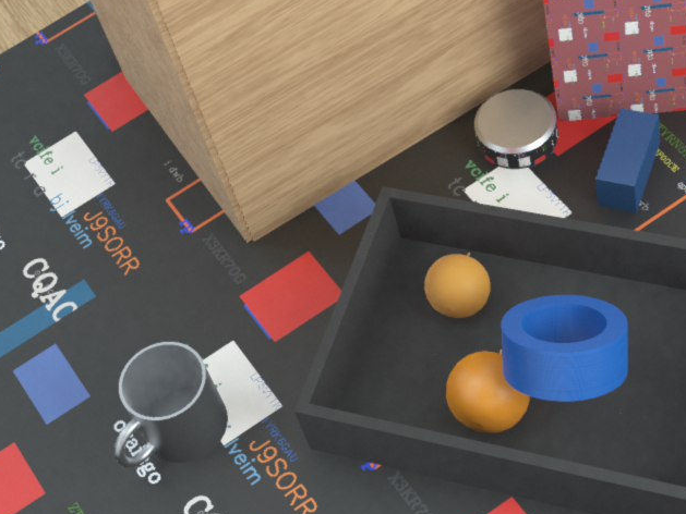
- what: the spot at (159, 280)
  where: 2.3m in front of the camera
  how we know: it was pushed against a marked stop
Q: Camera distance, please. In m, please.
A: 2.3
